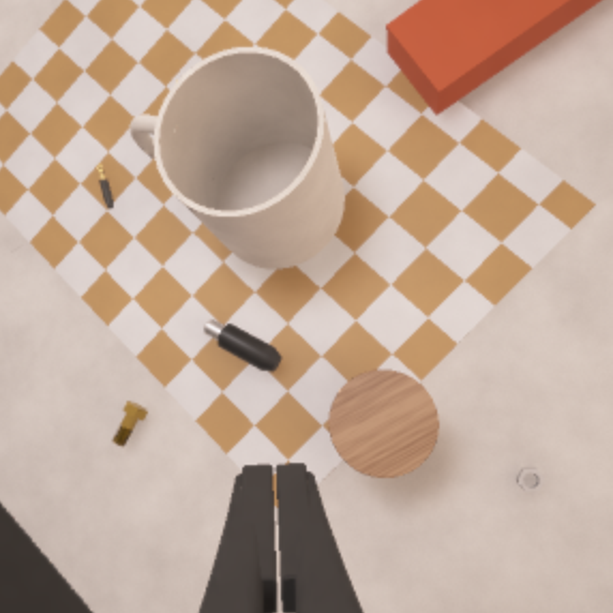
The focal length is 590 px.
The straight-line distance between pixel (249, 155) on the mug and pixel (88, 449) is 24 cm.
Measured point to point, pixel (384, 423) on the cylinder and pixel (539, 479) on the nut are 11 cm apart.
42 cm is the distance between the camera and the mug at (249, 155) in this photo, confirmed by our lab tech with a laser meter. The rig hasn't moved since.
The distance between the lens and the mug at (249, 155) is 42 cm.
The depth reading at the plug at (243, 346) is 38 cm.
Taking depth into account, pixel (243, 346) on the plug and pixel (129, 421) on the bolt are 10 cm apart.
